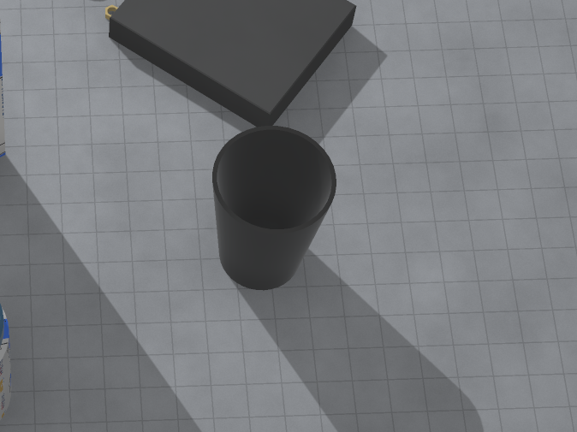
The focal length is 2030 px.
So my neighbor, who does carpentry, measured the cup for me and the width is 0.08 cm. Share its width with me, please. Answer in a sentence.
0.08 cm can't be right. It looks like about 0.08m.

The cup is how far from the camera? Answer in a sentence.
That's 1.36m.

